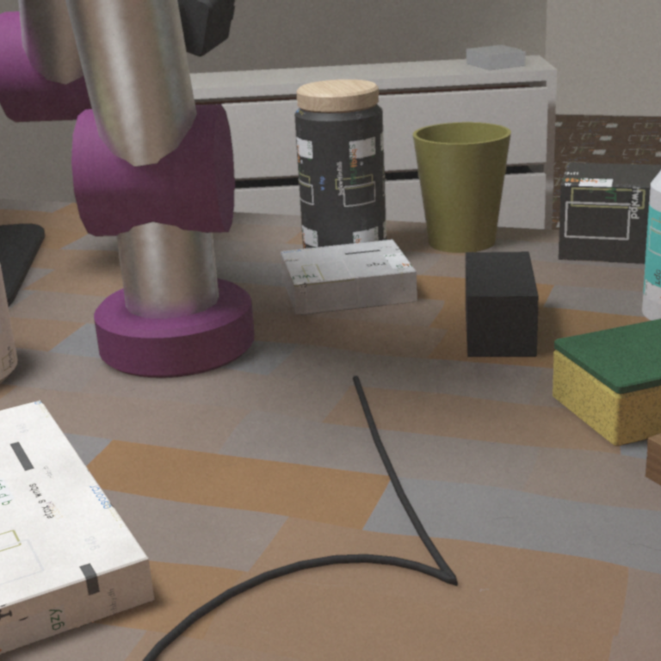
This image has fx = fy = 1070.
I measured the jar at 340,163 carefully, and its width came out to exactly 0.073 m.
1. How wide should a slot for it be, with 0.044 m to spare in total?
0.117 m
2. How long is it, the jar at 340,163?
0.137 m
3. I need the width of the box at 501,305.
0.049 m
